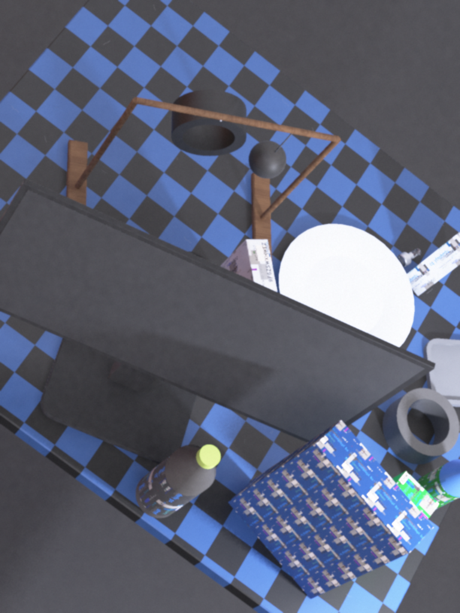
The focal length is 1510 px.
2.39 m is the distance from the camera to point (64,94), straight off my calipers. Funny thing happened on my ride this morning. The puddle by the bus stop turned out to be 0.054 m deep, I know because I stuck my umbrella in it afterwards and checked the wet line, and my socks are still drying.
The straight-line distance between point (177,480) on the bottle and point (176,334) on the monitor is 0.2 m.
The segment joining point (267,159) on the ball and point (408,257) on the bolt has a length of 0.39 m.
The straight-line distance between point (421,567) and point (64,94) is 1.43 m.
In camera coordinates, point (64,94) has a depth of 2.39 m.
